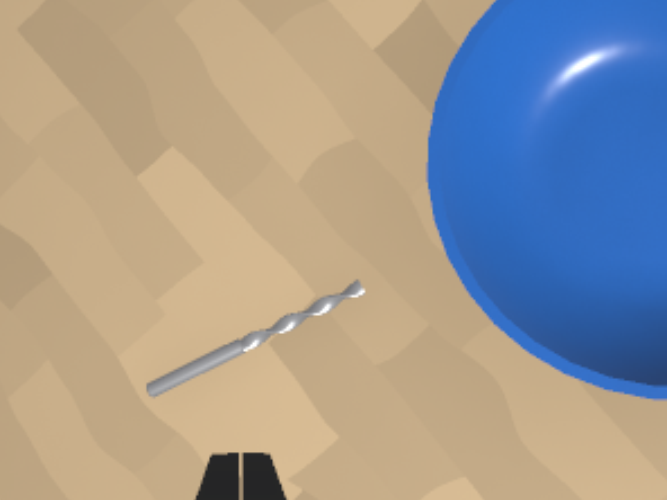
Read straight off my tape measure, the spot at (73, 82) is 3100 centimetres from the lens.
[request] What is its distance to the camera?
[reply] That 3100 centimetres doesn't fit this picture. I'd estimate 25.6 centimetres.
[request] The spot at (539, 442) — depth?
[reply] About 23.4 centimetres
